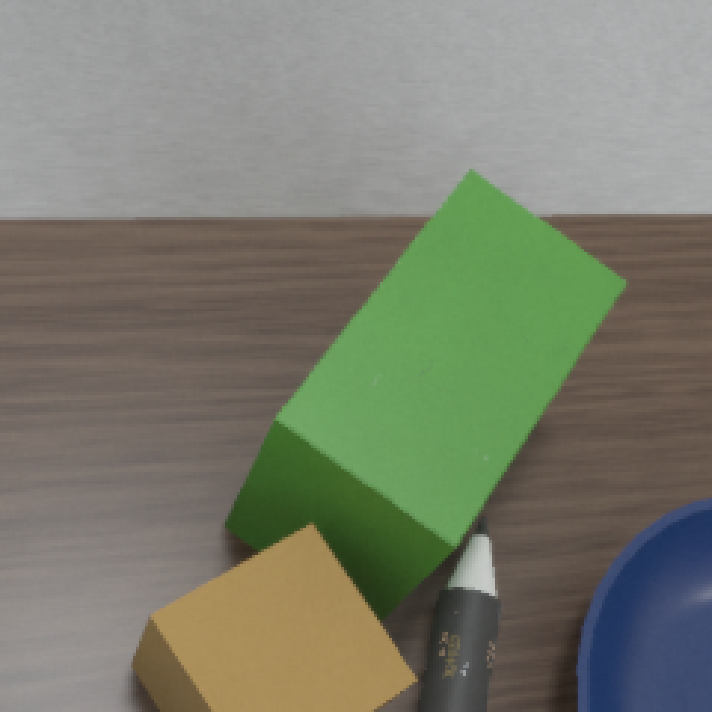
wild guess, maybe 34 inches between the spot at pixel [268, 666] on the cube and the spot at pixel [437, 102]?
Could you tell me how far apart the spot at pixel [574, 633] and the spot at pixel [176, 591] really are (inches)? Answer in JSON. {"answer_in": 4.5}
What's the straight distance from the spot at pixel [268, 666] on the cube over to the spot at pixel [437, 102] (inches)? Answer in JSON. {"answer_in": 42.4}
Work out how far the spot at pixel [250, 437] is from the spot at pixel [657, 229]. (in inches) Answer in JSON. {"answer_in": 6.5}
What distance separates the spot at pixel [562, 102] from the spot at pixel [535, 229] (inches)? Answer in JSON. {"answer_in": 41.9}
